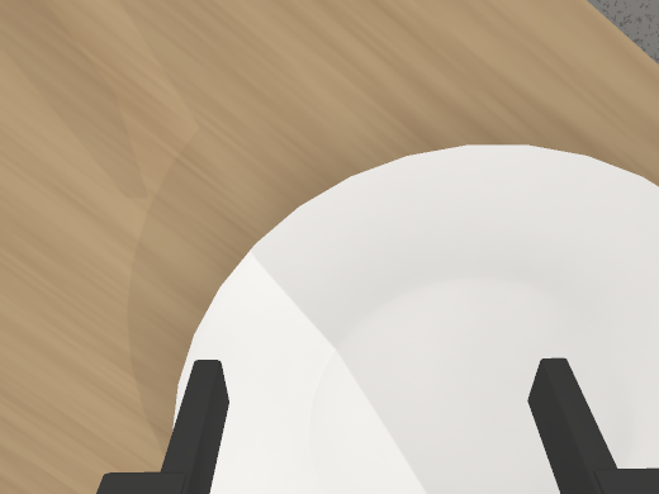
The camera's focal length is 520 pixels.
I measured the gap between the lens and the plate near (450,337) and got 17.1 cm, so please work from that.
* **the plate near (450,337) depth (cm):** 17.1
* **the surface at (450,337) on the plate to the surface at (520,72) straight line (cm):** 8.7
